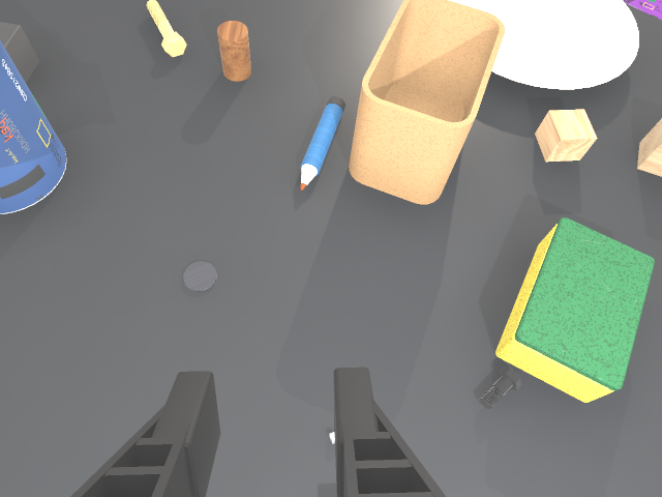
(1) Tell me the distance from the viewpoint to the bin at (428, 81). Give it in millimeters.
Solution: 399
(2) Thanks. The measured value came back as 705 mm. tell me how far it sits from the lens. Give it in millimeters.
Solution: 705
